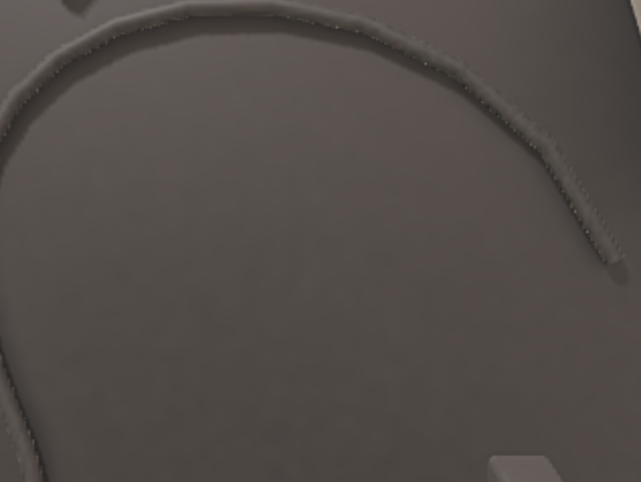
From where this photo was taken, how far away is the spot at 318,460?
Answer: 18 centimeters
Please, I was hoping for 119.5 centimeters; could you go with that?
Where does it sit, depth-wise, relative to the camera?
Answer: 18 centimeters
